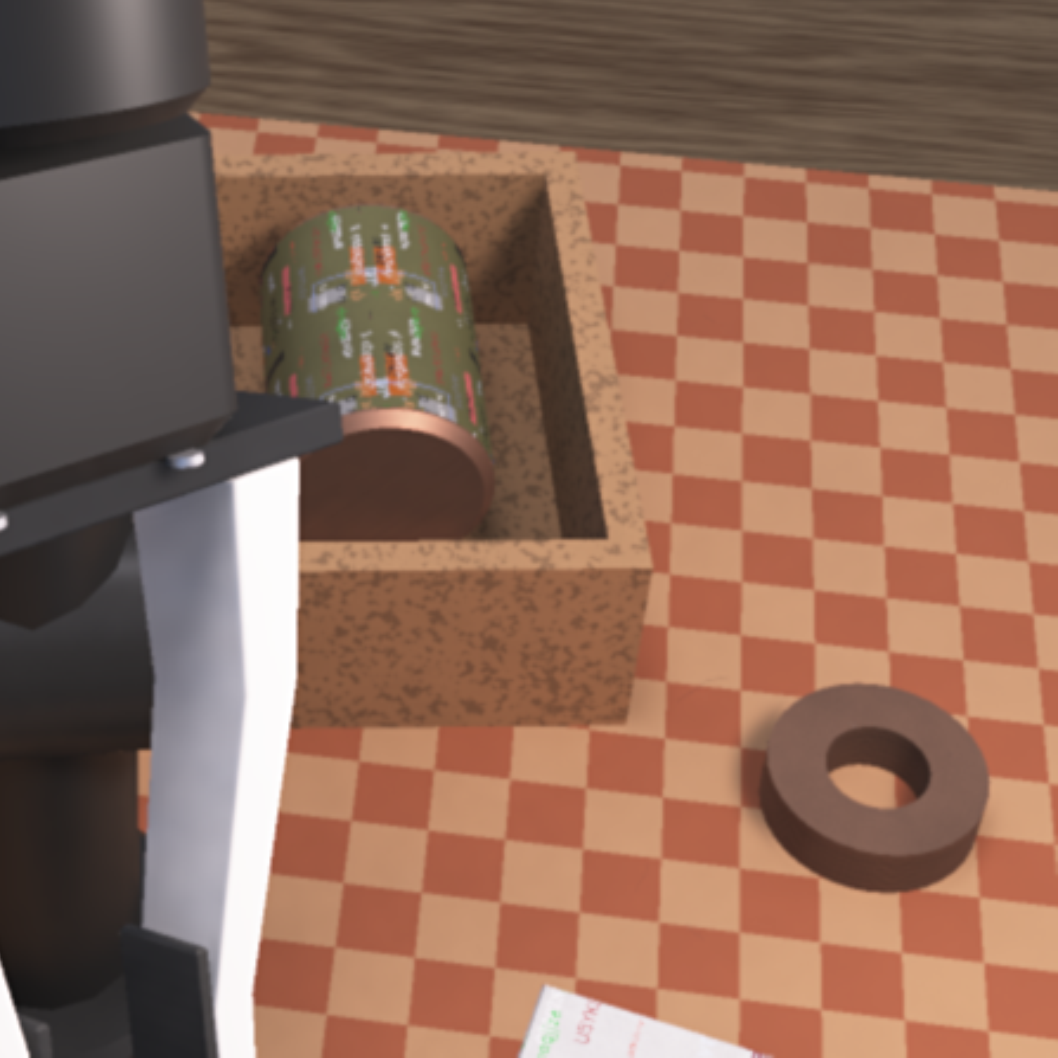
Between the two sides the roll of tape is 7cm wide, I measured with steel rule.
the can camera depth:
101cm
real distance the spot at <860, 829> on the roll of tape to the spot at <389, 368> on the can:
22cm
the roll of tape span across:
7cm
